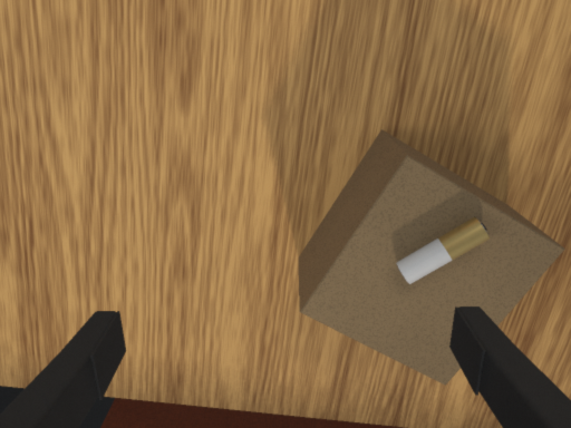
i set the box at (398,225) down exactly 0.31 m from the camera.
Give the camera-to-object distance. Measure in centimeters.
Using the given value, 31 cm.
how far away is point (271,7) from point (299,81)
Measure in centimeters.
Straight line: 5.9 cm.
